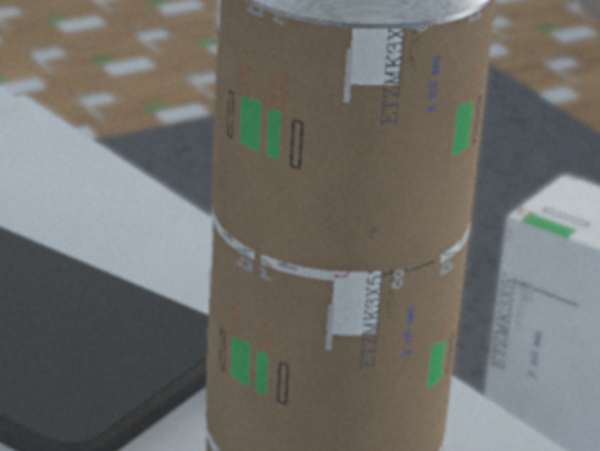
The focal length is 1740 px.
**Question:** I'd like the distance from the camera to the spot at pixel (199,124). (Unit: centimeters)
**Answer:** 150.2

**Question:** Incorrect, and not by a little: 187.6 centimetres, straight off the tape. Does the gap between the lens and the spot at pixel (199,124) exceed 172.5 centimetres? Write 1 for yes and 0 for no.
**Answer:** 1

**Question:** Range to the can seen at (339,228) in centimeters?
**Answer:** 41.2

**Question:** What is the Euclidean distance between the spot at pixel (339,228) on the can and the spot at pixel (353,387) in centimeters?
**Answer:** 4.6

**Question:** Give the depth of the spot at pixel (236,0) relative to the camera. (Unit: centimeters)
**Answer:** 40.1

